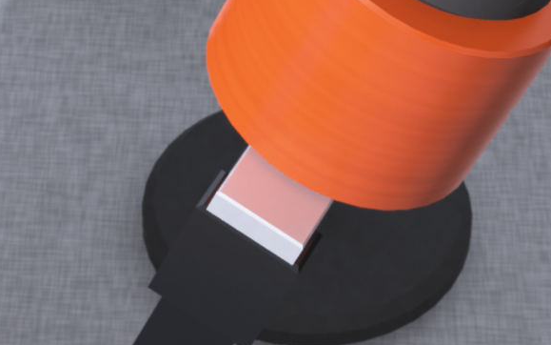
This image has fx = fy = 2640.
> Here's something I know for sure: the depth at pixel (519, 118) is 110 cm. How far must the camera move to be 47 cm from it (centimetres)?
63 cm
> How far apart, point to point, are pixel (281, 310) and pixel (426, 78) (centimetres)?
52.7 cm
